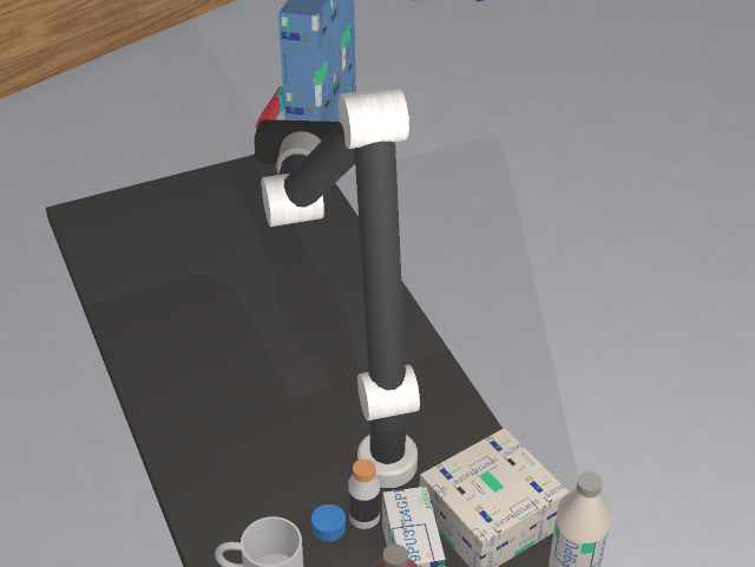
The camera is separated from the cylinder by 6 feet.
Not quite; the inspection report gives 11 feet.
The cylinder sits 11 feet from the camera.
